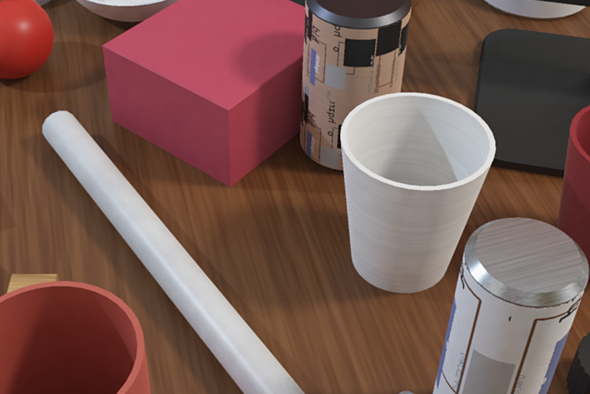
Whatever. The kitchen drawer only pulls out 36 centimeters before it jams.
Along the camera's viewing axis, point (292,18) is 67 centimeters out.
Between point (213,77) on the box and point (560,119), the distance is 25 centimeters.
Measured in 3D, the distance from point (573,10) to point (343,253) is 35 centimeters.
